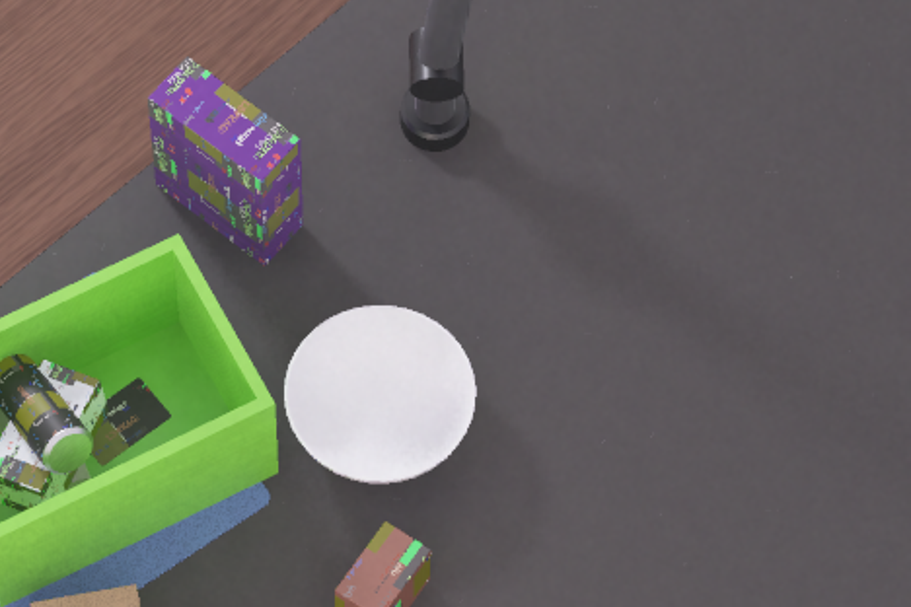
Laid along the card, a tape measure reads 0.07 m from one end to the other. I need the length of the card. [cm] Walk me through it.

Actual size: about 7.0 cm (from the question)
Answer: 7.0 cm
